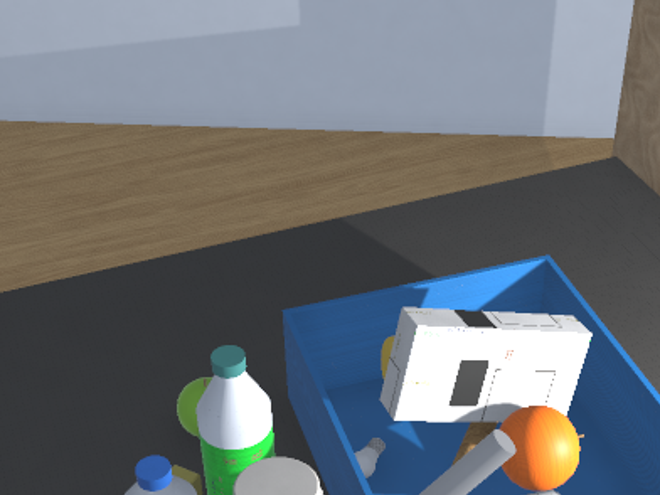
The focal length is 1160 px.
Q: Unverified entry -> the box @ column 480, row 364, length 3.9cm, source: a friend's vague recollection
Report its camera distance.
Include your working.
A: Real size ≈ 18.5 cm
Edges: (389, 363), (577, 372)
Apparent size = √((577 - 389)² + (372 - 363)²) = 188 px
Distance from the camera = focal length · real size / apparent size = 1160 · 18.5 / 188 = 114.1 cm
